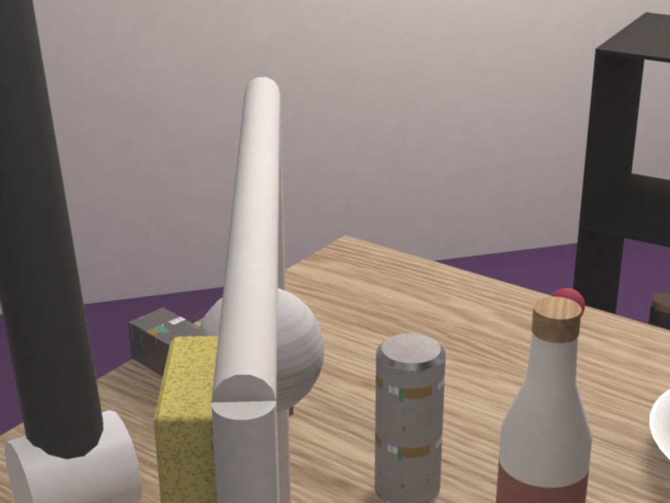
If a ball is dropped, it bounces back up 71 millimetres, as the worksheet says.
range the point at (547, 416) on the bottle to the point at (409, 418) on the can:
157 millimetres.
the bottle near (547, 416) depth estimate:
724 millimetres.
